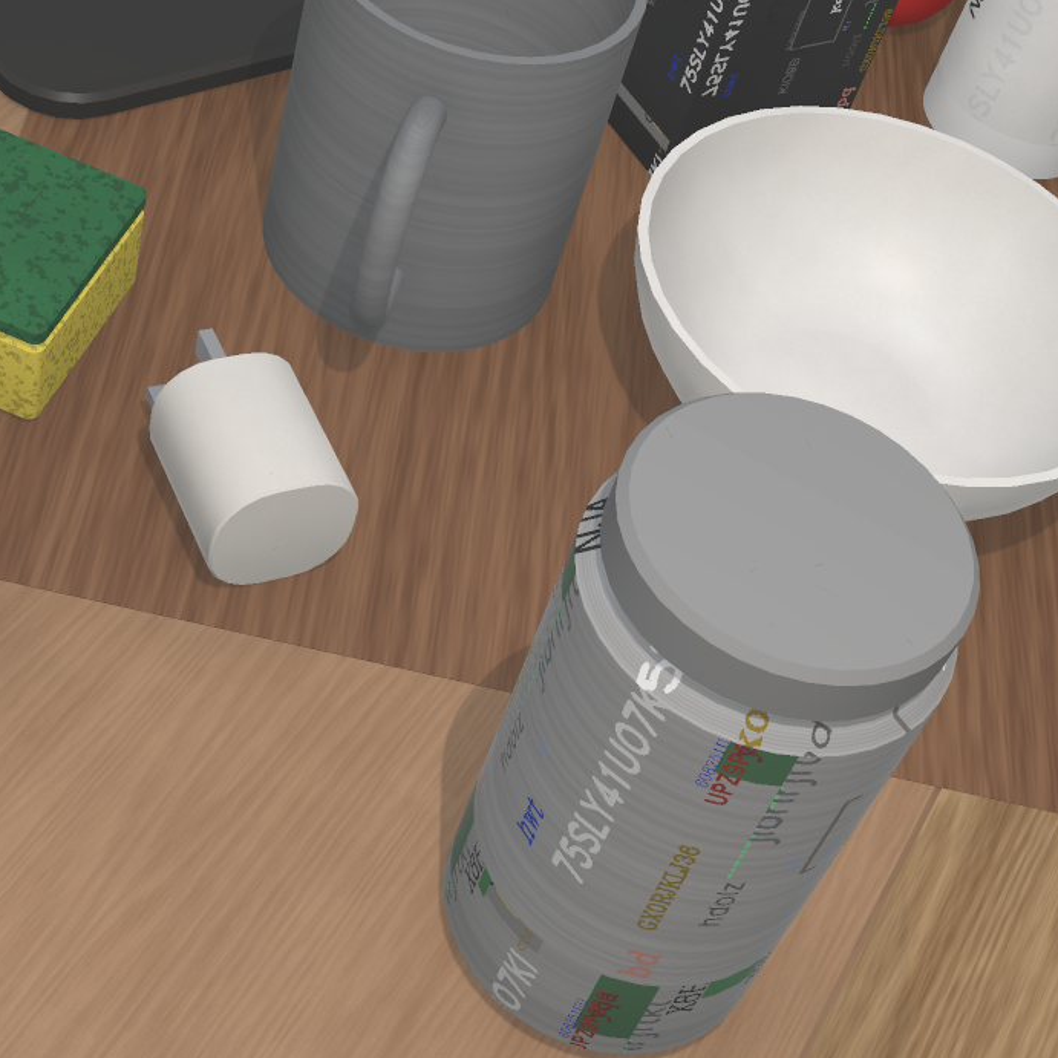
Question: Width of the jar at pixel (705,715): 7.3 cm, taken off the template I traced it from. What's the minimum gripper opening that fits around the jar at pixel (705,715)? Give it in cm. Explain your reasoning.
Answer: True span ≈ 7.3 cm (given)
There's nothing to calculate: the width is 7.3 cm.
